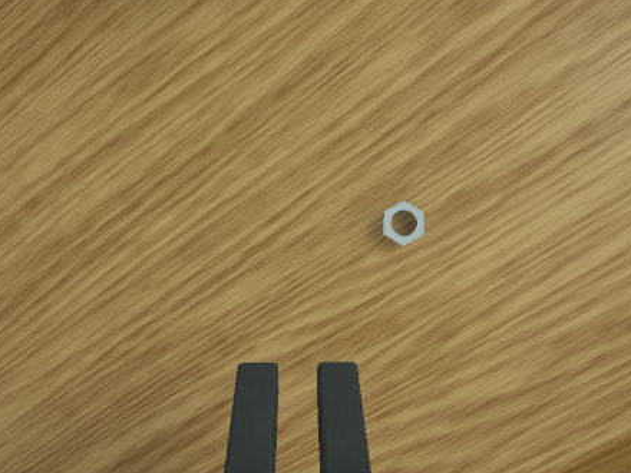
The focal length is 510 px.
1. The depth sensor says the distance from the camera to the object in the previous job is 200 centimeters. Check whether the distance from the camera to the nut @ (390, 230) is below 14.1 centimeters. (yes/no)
no
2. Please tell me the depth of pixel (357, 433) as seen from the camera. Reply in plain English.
12.6 centimeters.
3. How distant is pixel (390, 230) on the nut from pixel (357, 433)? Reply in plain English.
Close to 10 centimeters.
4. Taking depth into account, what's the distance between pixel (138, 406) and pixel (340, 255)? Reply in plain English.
My estimate is 12.4 centimeters.
